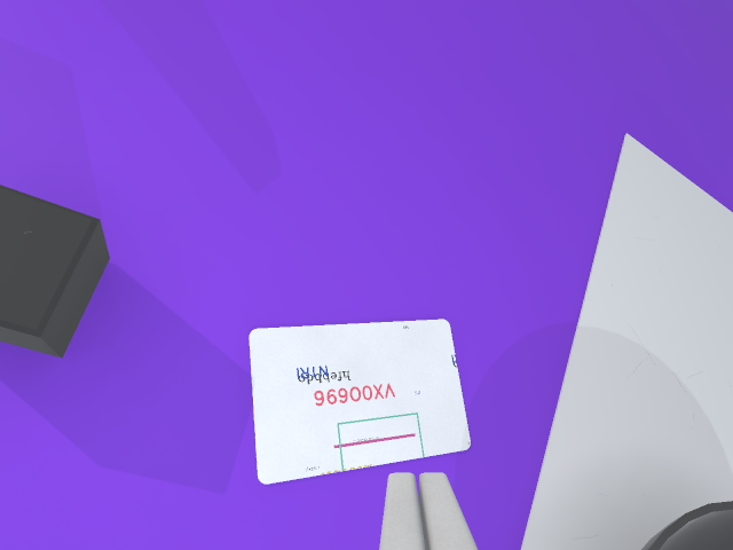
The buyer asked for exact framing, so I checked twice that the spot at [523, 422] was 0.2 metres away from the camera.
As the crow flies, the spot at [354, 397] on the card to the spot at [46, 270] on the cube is 0.102 metres.
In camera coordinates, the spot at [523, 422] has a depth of 0.2 metres.
